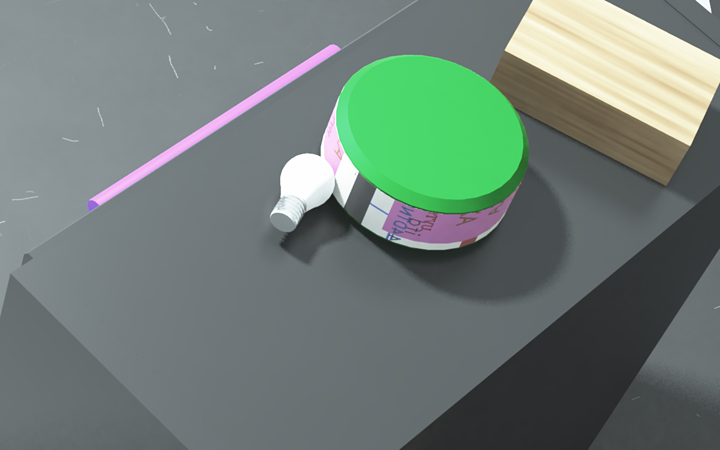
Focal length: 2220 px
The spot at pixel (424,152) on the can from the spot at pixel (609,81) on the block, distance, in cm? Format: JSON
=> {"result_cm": 10.9}
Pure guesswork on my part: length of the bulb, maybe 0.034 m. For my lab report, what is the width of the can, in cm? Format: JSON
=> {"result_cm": 8.4}
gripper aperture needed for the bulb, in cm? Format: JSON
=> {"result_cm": 2}
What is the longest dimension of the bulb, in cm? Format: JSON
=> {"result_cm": 3.5}
